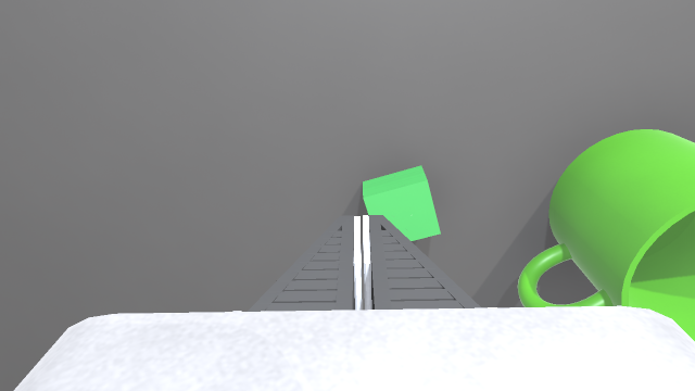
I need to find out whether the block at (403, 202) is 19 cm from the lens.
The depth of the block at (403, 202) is 23 cm.
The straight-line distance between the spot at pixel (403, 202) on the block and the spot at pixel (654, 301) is 15 cm.
